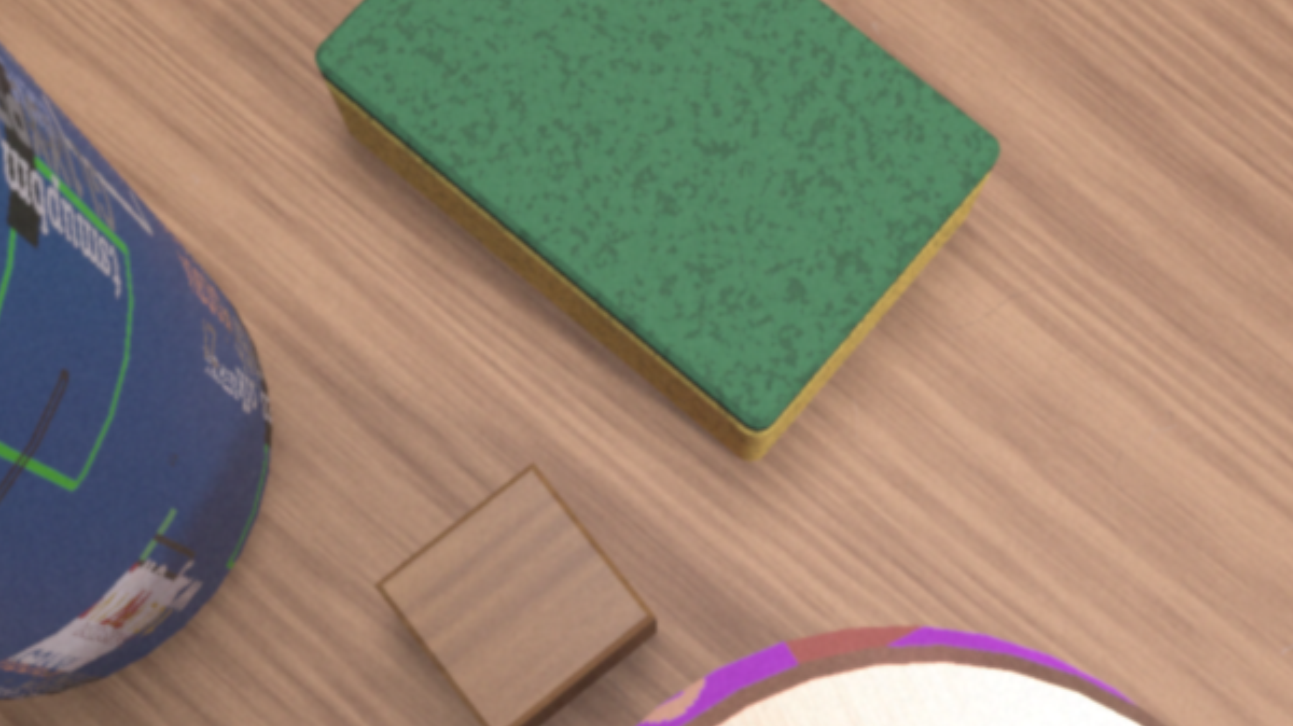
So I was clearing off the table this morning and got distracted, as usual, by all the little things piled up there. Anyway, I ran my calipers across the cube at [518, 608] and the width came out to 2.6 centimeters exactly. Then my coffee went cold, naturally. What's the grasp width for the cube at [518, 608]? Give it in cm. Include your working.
Physical size ≈ 2.6 cm, as given
So the width is 2.6 cm.
